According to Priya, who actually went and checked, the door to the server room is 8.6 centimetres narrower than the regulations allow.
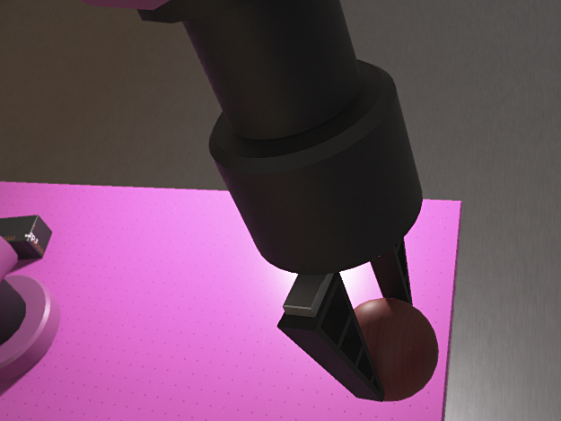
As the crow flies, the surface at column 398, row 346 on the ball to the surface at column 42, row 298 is 59.1 centimetres.
